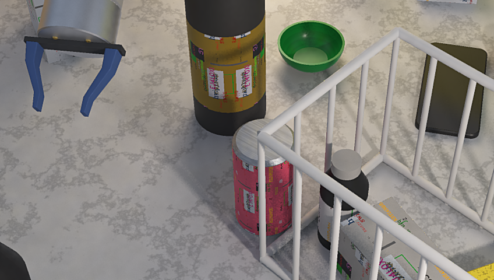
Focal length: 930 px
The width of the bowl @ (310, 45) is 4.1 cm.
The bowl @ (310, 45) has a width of 4.1 cm.
